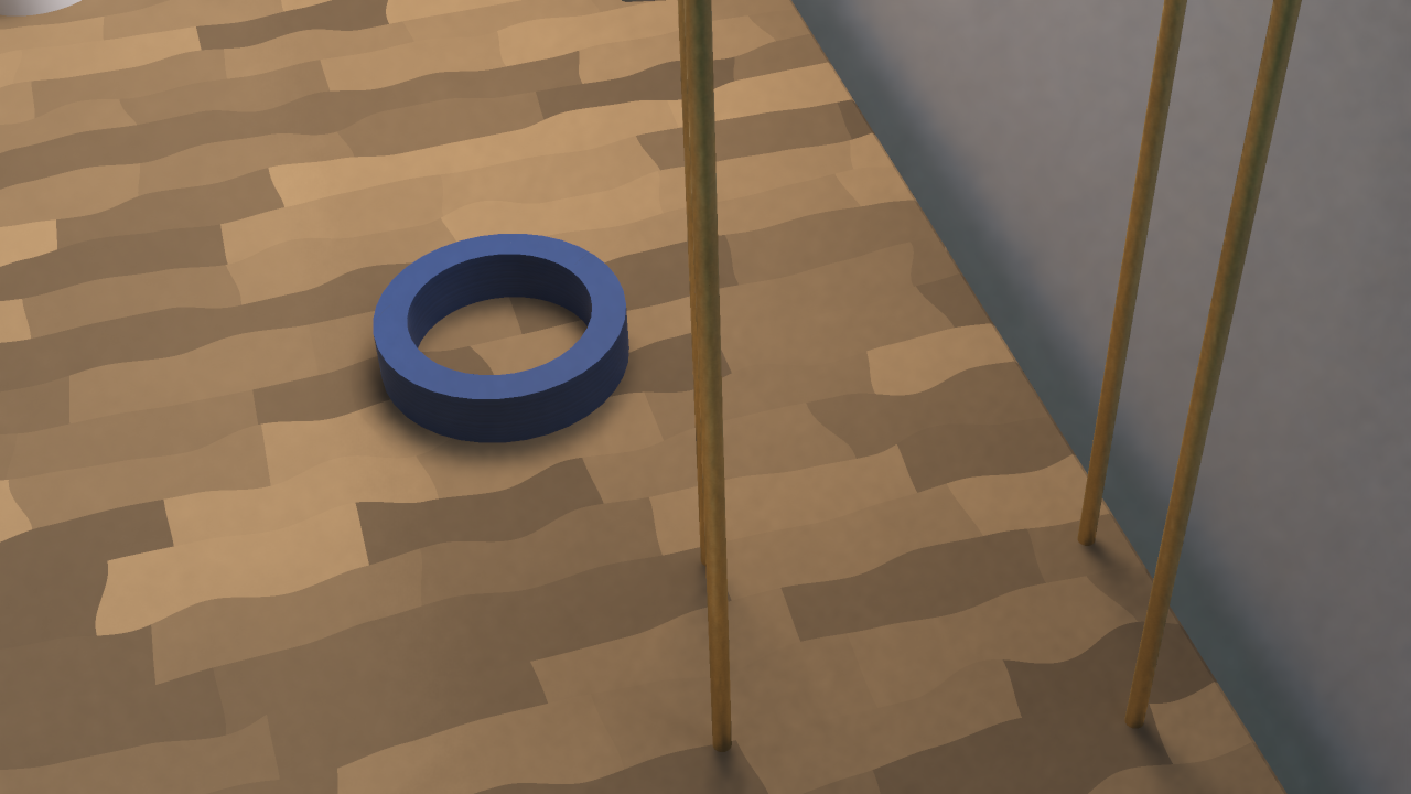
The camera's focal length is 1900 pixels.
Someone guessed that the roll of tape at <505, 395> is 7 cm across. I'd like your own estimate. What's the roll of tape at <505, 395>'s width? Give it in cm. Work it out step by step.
Distance from the camera ≈ 76.7 cm
Edges: (377, 353), (626, 322)
Apparent size = √((626 − 377)² + (353 − 322)²) = 251 px
Physical size = distance from the camera × apparent size / focal length = 76.7 × 251 / 1900 = 10.1 cm
